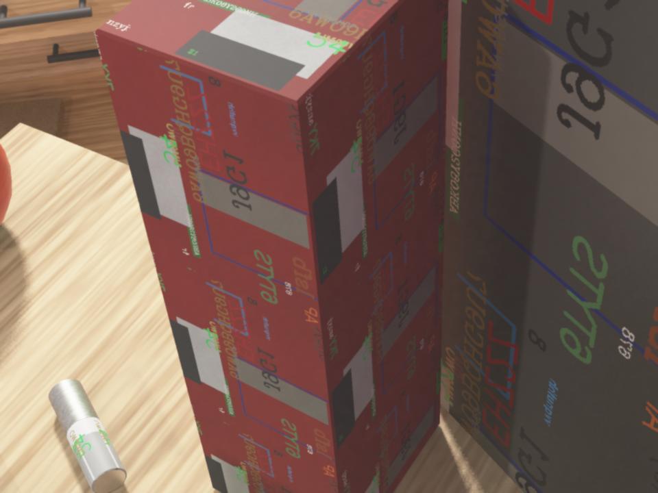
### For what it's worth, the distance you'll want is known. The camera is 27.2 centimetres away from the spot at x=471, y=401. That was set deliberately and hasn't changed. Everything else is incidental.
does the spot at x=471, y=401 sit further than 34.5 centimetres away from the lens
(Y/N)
N

